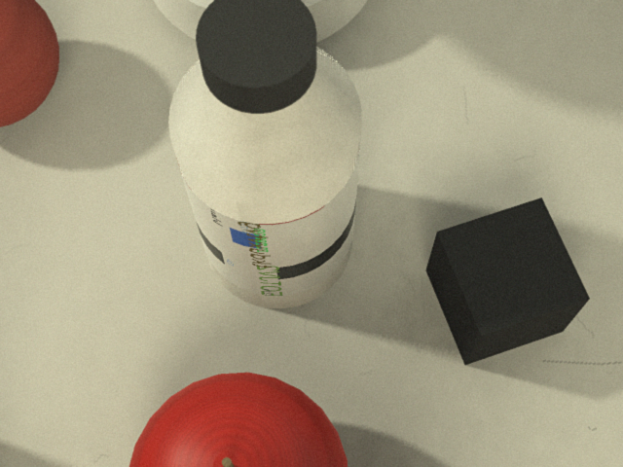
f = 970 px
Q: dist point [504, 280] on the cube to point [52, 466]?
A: About 16.7 cm.
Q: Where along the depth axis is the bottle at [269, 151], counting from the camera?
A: About 25.6 cm.
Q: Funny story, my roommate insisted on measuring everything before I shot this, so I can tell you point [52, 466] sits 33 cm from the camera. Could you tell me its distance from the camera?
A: 33 cm.
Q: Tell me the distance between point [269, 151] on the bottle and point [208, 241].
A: About 7.1 cm.
